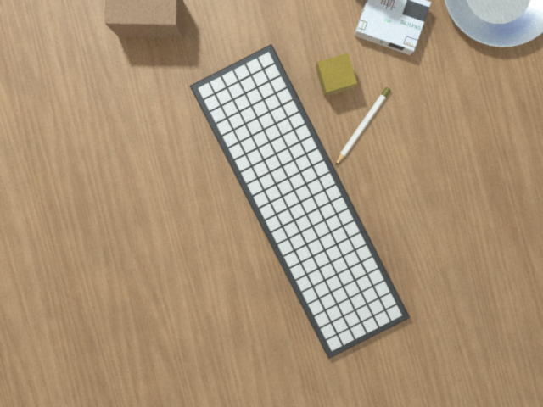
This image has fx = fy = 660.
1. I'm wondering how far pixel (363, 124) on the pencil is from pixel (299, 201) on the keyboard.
5.6 inches
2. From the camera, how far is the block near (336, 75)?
35.2 inches
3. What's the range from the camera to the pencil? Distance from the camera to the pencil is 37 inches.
37 inches
